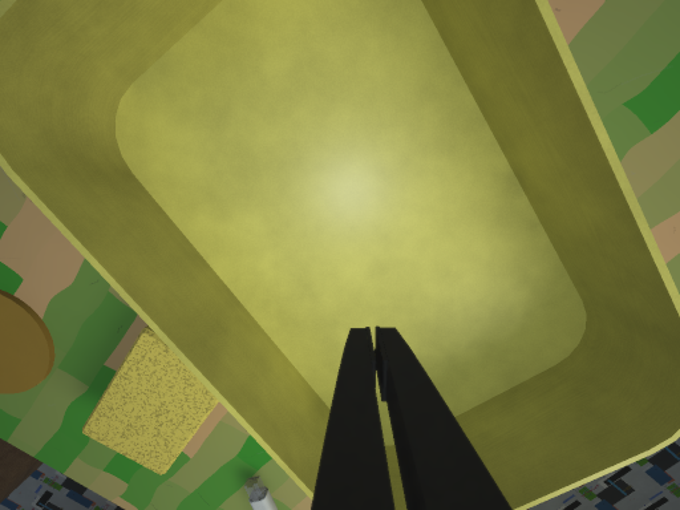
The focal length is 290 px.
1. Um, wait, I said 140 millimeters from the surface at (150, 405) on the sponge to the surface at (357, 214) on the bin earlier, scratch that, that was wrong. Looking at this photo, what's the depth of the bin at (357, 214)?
The bin at (357, 214) has a depth from the camera of 181 millimeters.
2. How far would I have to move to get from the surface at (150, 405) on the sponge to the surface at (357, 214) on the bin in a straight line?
Between the surface at (150, 405) on the sponge and the surface at (357, 214) on the bin, the distance is 187 millimeters.
